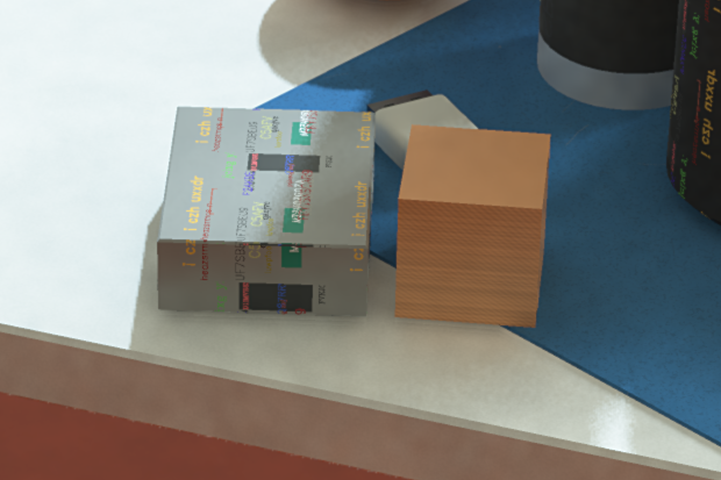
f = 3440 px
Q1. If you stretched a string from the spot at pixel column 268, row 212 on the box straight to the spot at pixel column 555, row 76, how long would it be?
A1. 165 mm

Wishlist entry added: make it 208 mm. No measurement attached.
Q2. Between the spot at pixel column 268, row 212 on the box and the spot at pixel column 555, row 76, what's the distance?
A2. 165 mm

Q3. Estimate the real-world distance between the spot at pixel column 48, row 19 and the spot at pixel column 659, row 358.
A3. 304 mm

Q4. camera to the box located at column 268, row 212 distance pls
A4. 1122 mm

